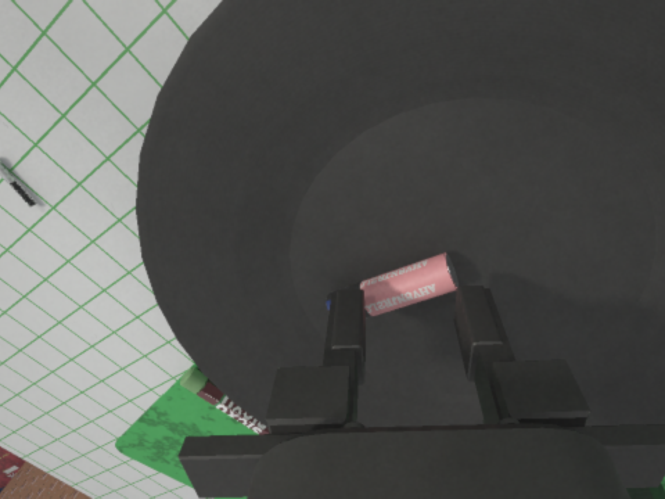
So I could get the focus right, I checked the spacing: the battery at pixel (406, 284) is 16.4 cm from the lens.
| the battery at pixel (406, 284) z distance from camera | 16.4 cm |
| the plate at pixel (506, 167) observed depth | 14.6 cm |
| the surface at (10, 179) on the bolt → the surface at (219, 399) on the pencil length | 13.8 cm |
